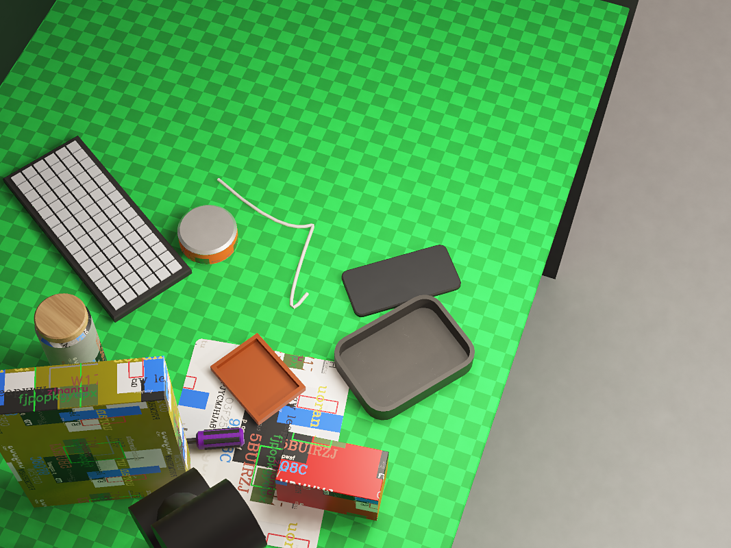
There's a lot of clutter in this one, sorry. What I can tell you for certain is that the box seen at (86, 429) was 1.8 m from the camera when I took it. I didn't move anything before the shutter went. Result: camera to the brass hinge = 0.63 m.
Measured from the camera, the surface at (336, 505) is 2.02 m away.
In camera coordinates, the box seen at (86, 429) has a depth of 1.8 m.
